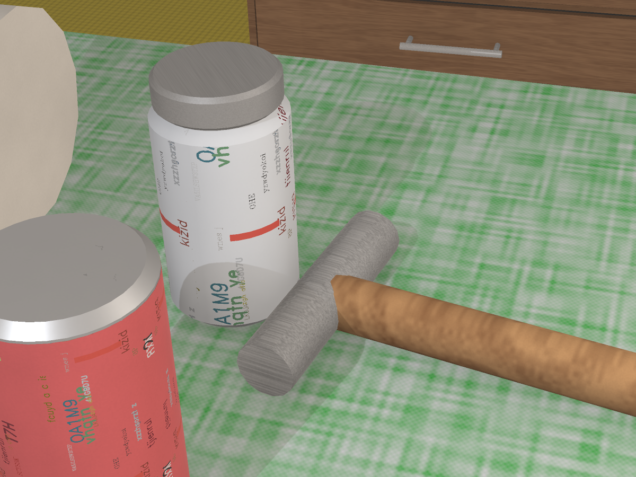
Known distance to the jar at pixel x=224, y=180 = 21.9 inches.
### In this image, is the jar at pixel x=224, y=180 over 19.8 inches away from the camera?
Yes

